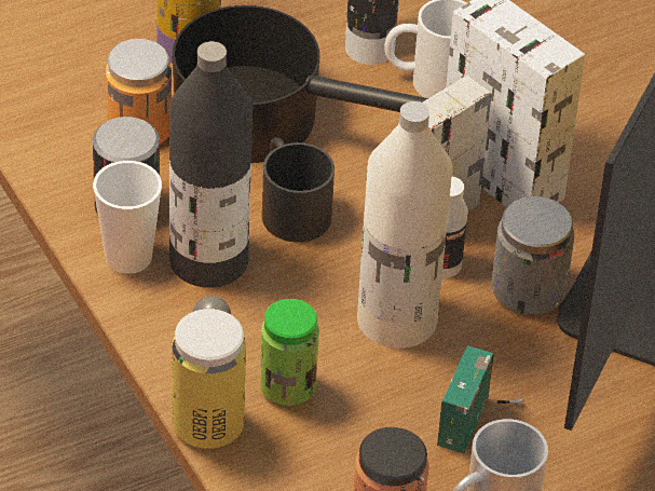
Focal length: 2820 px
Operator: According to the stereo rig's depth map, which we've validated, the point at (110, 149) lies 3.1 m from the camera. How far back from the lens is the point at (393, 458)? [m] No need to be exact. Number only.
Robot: 2.8
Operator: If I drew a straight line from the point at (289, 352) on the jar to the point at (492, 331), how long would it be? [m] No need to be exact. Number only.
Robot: 0.3
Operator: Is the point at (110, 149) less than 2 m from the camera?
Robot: no
